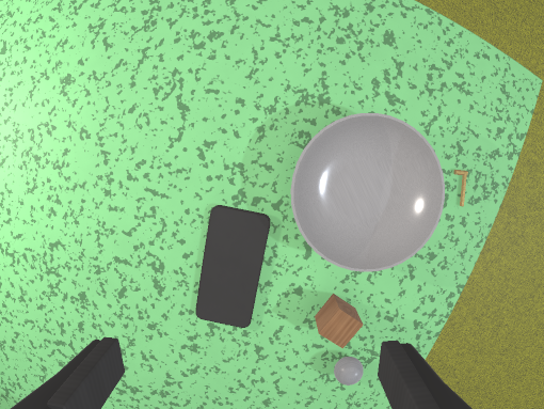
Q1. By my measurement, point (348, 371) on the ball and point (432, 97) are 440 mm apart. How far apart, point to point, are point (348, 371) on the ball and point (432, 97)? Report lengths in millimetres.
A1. 440 mm

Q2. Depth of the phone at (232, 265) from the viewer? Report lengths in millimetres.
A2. 538 mm

